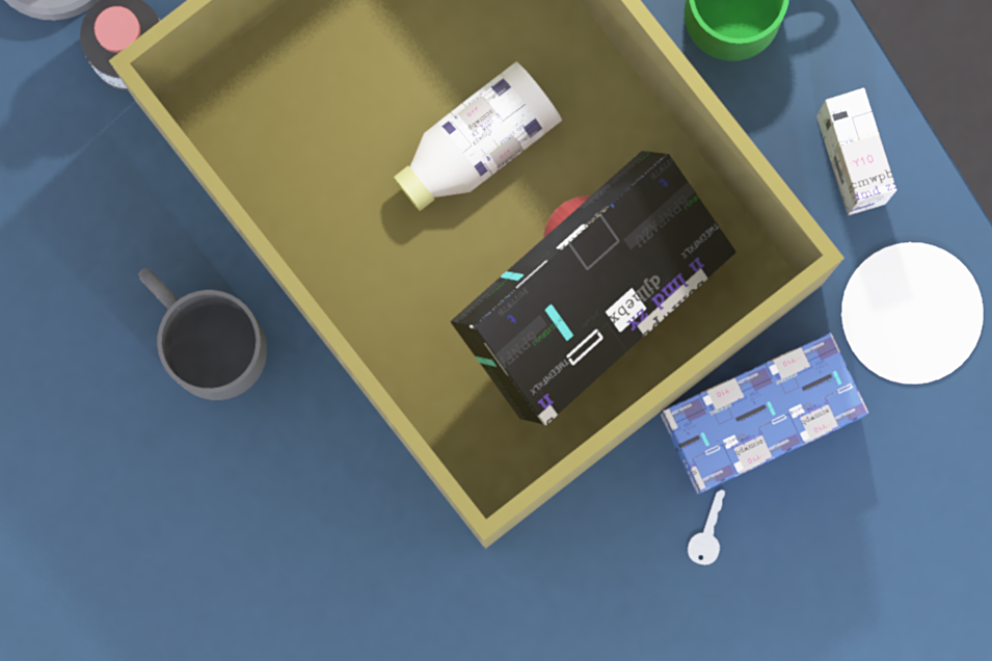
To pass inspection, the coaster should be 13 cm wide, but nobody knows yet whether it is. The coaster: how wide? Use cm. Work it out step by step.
Distance ≈ 321.8 cm
Opposite edges: (841, 313), (982, 313)
Size in pixels = 982 - 841 = 141 px
Focal length ≈ 4580 px
Actual size = distance × size in pixels / focal length = 321.8 × 141 / 4580 = 9.9 cm
